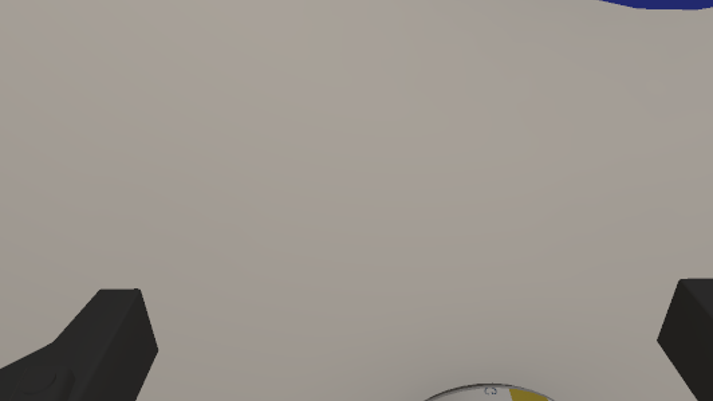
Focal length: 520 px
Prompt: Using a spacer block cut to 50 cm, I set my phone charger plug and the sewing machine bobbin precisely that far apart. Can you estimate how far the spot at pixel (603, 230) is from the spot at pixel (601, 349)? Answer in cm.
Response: around 4.7 cm

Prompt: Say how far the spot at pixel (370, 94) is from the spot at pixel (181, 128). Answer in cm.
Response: around 4.4 cm

